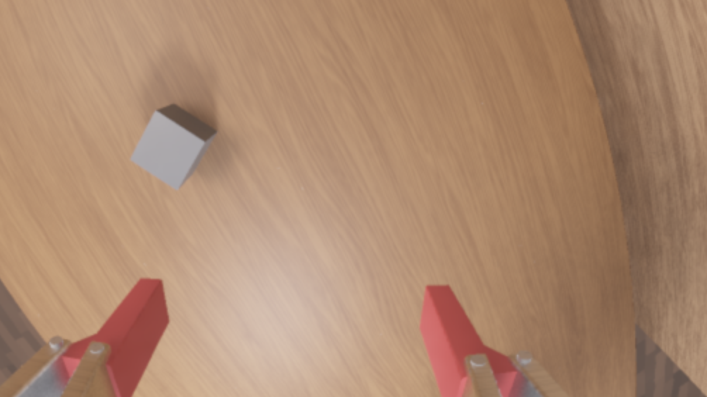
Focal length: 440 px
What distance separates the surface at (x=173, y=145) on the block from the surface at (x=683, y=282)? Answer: It comes to 700mm.
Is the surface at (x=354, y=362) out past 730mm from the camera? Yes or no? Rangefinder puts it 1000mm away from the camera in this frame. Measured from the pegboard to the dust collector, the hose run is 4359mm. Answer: Yes
